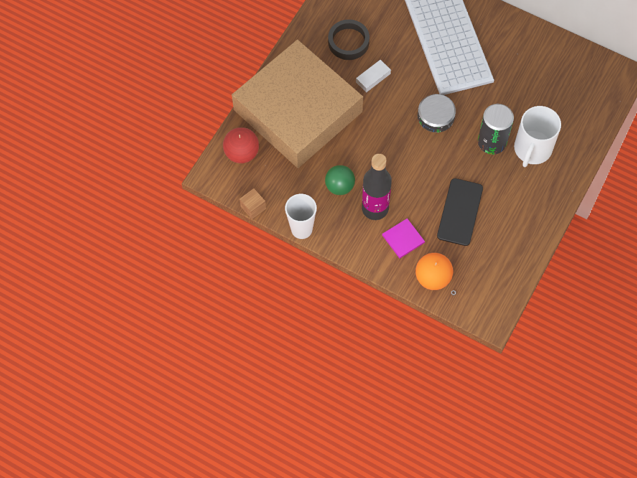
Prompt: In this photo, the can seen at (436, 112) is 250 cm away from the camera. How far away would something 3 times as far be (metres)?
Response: That comes to 7.5 m.

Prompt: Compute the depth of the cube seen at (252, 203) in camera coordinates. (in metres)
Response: The depth is 2.42 m.

